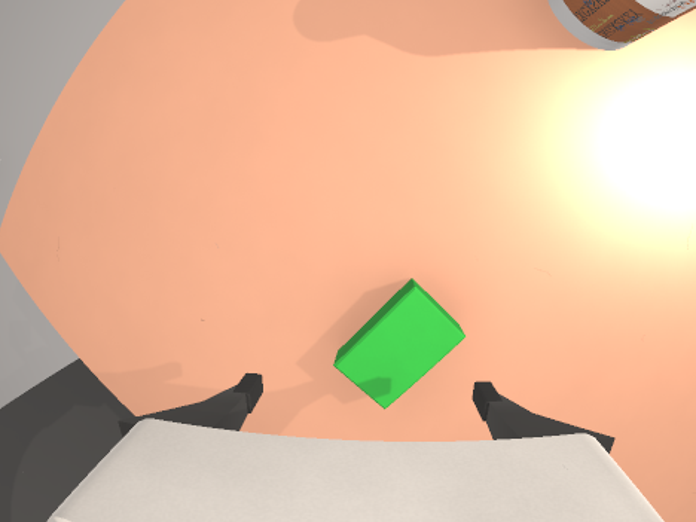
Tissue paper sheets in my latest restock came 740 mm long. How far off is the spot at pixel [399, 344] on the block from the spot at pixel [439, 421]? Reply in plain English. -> The spot at pixel [399, 344] on the block and the spot at pixel [439, 421] are 67 mm apart.
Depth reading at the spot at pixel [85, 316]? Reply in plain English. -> The depth of the spot at pixel [85, 316] is 218 mm.
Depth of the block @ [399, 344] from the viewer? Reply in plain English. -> Relative to the camera, the block @ [399, 344] sits at a depth of 176 mm.
